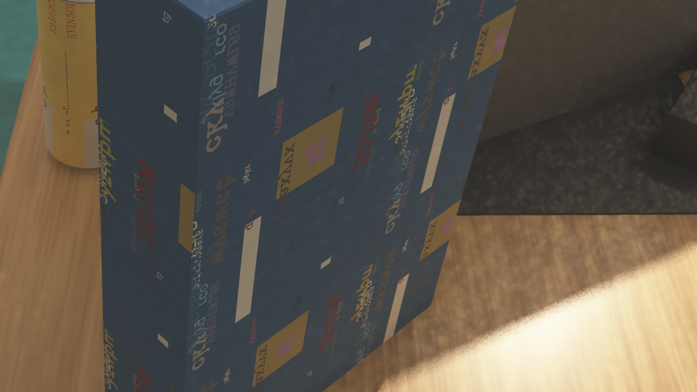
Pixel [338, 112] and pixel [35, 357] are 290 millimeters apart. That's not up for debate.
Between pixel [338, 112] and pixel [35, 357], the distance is 290 millimeters.
